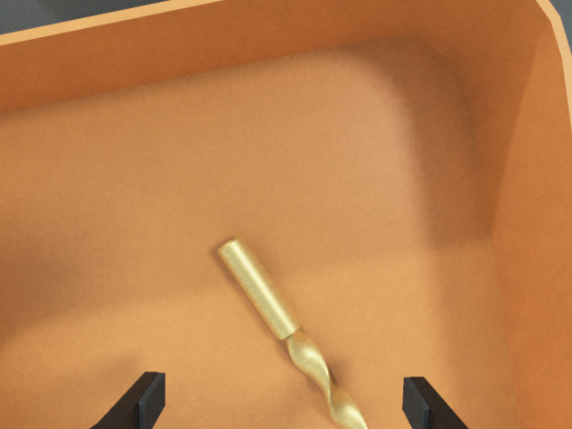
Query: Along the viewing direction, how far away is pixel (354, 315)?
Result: About 14.4 cm
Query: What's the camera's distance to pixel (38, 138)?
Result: About 14 cm
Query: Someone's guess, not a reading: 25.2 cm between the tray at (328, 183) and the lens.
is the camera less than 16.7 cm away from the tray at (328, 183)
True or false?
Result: True
